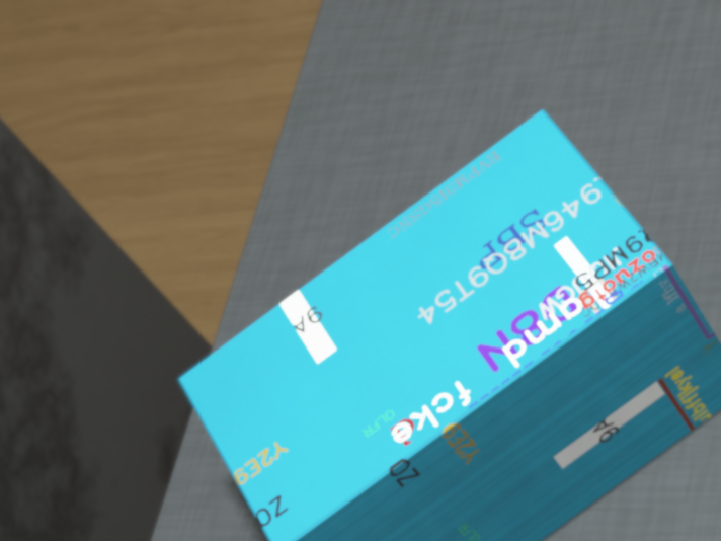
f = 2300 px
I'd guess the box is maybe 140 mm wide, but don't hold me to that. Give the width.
134 mm.
